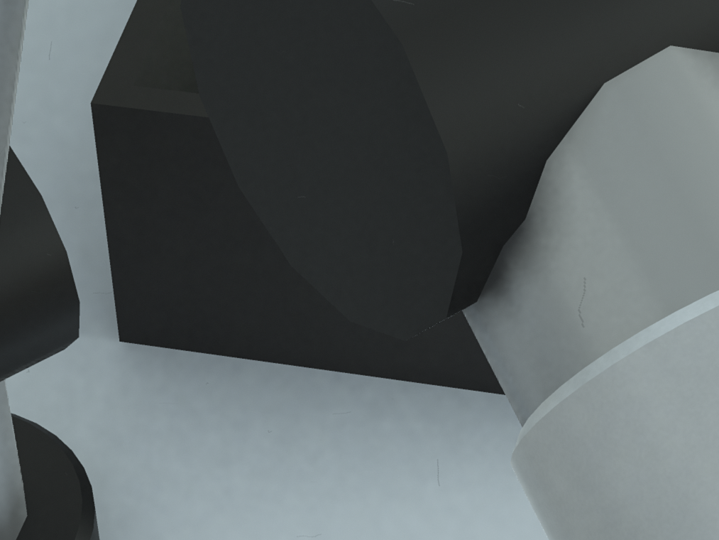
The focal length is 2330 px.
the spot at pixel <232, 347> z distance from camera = 90 cm.
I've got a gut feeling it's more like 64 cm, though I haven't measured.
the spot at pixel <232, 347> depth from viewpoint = 90 cm.
